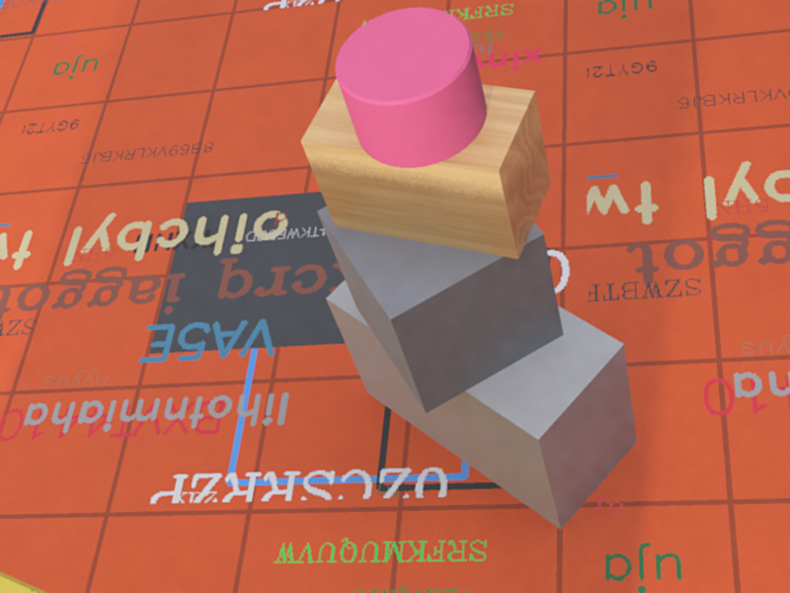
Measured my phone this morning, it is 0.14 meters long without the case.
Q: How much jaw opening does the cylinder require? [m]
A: 0.031 meters
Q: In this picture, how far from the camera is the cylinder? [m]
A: 0.272 meters
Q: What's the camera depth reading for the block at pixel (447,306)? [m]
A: 0.312 meters
